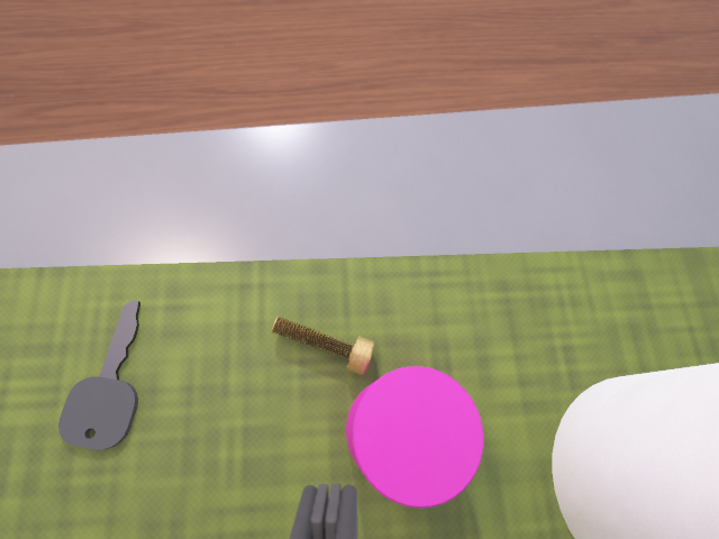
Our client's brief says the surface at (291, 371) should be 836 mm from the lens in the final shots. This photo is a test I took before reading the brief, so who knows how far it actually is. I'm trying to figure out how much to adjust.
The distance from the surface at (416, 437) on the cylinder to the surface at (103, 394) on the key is 128 mm.
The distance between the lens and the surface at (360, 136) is 235 mm.
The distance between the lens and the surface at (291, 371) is 191 mm.
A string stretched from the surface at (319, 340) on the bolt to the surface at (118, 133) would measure 1145 mm.
